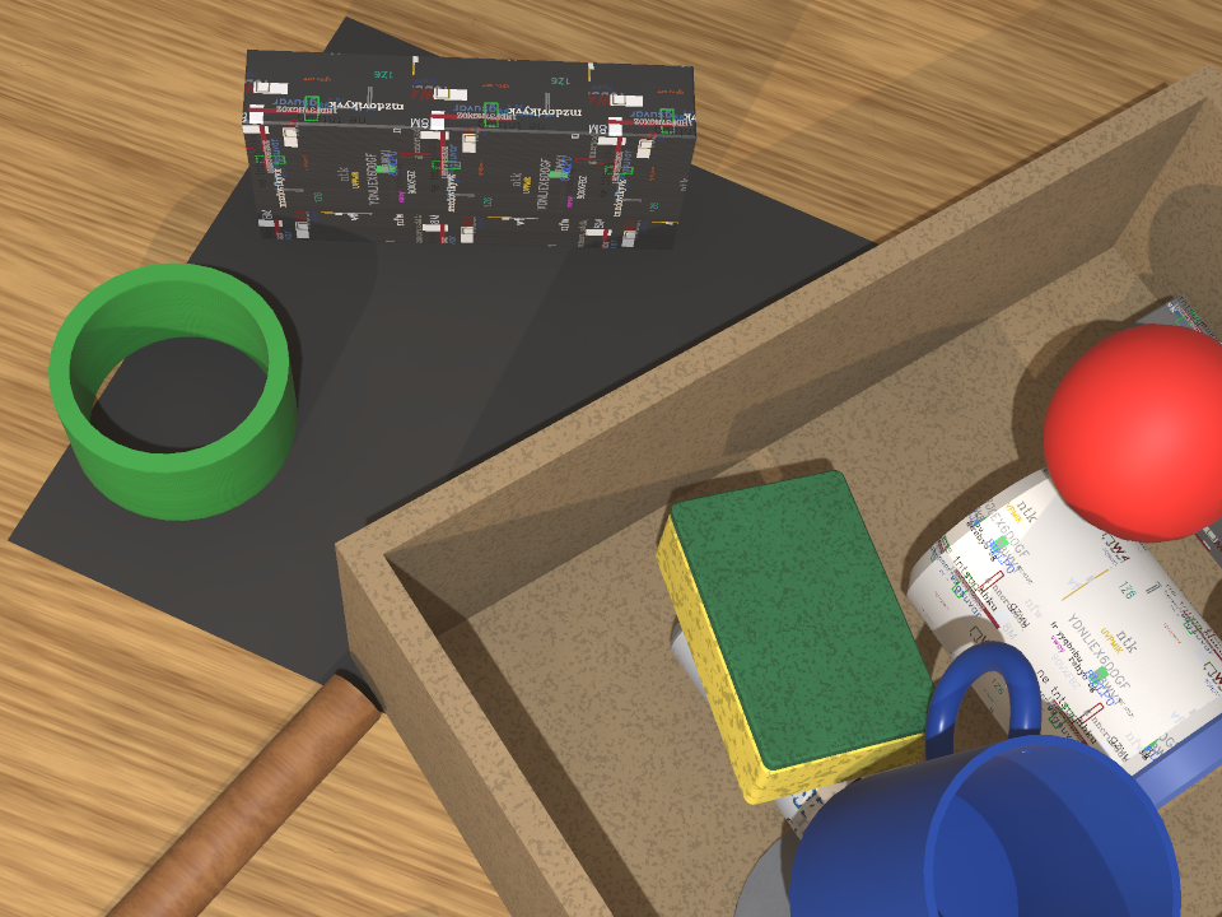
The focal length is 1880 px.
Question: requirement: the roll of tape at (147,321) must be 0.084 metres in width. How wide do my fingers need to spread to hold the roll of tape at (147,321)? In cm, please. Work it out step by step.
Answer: Depth ≈ 72.9 cm
Opposite edges: (63, 429), (288, 354)
Apparent size = √((288 − 63)² + (429 − 354)²) = 237 px
Physical size = depth × apparent size / focal length = 72.9 × 237 / 1880 = 9.2 cm
